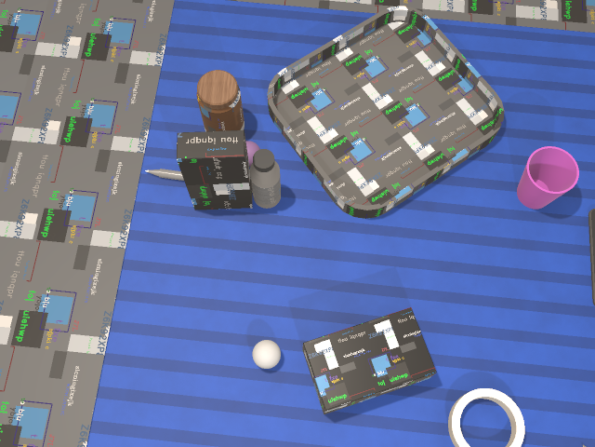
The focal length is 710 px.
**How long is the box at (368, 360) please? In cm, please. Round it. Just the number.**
16

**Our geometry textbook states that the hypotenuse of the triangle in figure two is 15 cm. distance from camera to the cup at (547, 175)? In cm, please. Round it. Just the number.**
109

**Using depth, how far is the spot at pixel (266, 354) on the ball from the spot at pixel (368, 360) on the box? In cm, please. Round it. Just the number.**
14

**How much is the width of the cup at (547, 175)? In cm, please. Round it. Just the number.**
10

